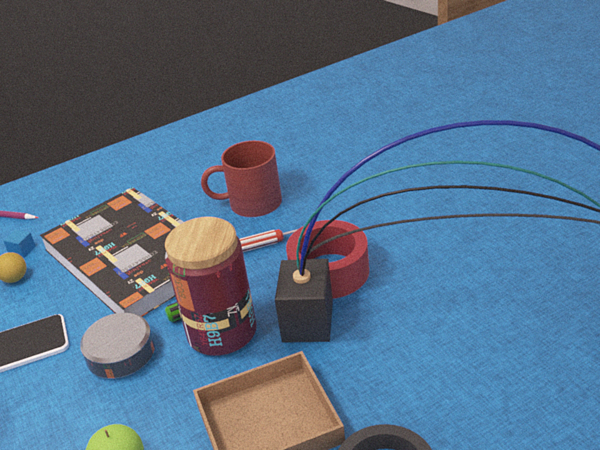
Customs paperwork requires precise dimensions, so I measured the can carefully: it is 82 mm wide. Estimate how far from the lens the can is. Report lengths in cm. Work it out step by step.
Actual size ≈ 8.2 cm (given)
Edges: (84, 356), (151, 334)
Size in pixels = √((151 − 84)² + (356 − 334)²) = 71 px
Focal length ≈ 780 px
Distance from the camera = focal length × actual size / size in pixels = 780 × 8.2 / 71 = 90.1 cm
